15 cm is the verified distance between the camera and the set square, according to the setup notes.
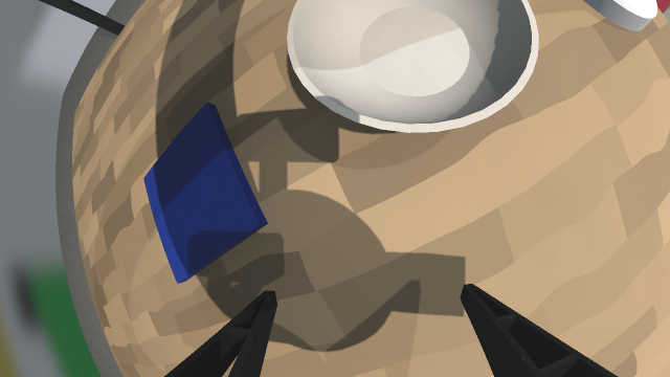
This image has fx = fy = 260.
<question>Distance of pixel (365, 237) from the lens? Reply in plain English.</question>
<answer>Pixel (365, 237) sits about 11.7 cm away.</answer>
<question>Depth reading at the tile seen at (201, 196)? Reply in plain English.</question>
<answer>14.2 cm, roughly.</answer>
